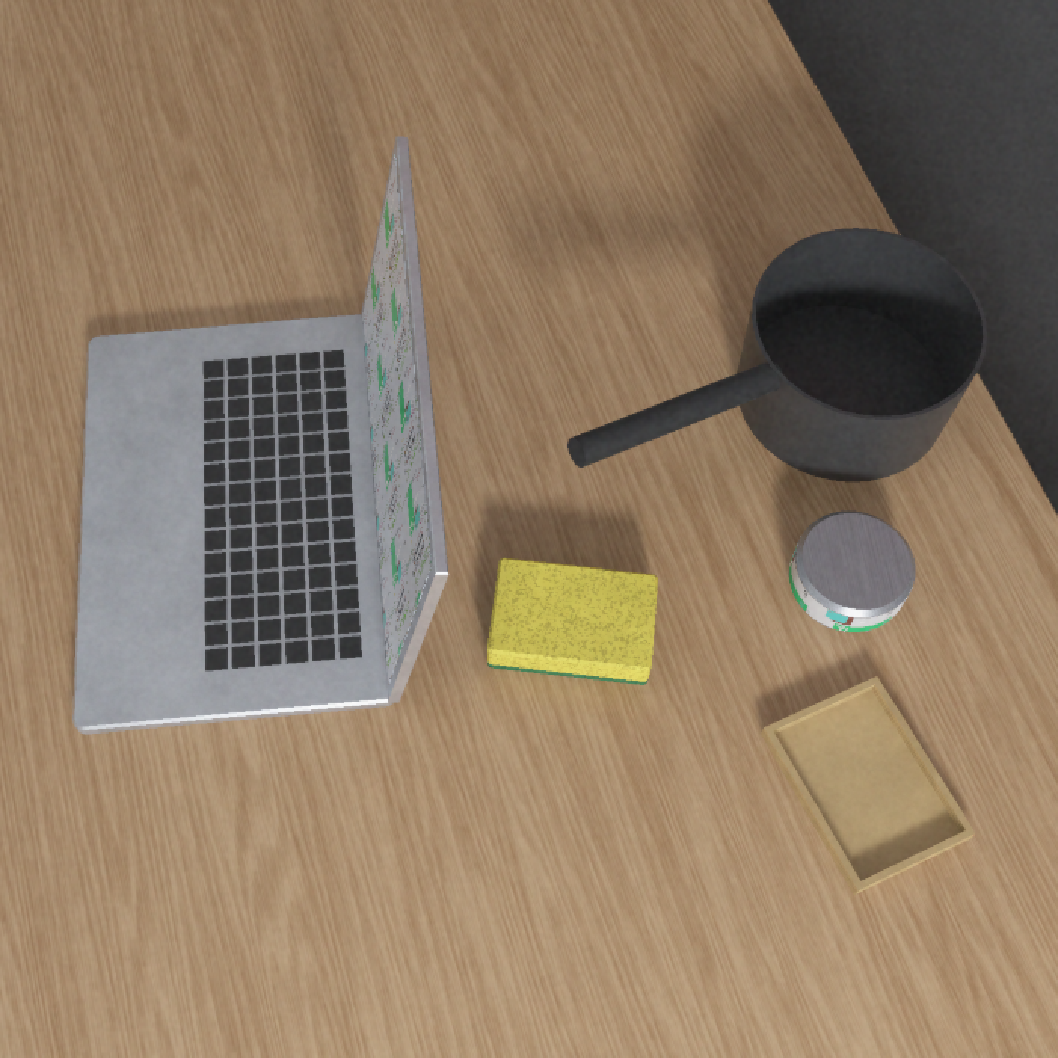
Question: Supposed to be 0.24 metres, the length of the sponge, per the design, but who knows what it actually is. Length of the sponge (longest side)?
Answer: 0.112 metres.

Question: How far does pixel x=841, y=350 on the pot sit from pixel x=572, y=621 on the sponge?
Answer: 0.332 metres.

